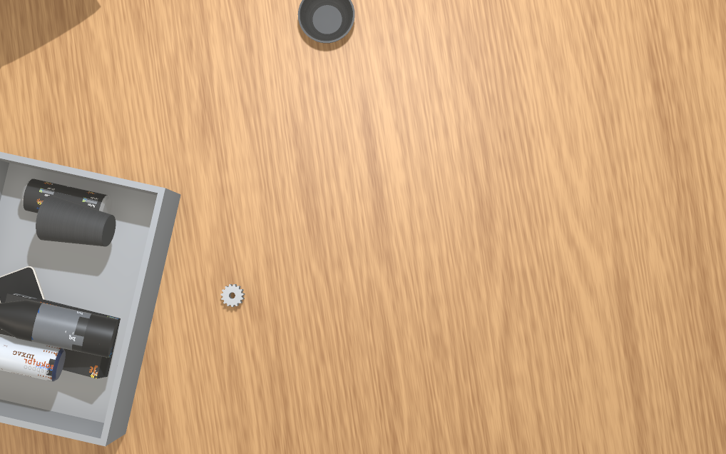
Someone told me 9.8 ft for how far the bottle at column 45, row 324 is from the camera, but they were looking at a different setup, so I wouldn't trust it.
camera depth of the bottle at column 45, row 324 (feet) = 4.8
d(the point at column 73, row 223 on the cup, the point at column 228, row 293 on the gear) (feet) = 0.9
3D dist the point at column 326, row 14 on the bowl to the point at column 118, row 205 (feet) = 1.5
